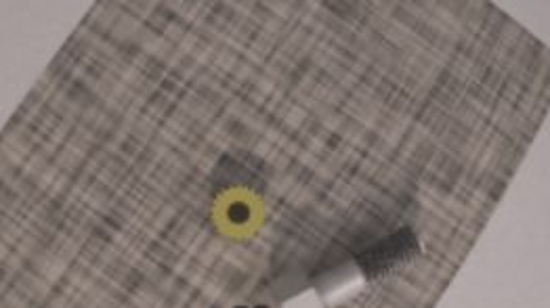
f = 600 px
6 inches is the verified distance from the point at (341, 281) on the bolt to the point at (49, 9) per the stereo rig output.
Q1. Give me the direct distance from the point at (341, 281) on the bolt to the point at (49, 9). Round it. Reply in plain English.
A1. It comes to 6 inches.

